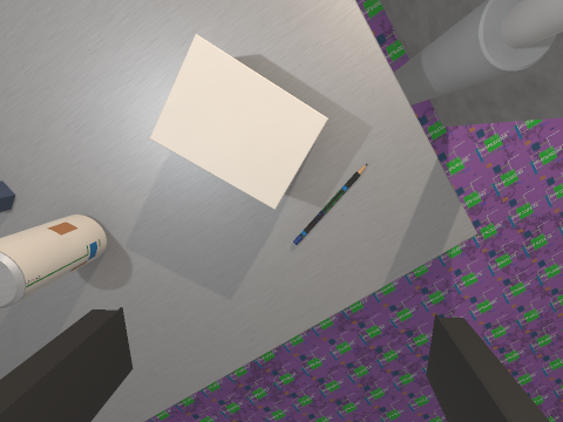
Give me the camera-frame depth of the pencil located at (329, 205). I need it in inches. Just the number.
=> 14.4
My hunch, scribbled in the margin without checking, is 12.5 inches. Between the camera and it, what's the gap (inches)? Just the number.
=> 14.4
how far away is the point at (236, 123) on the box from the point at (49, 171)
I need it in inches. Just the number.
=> 11.2
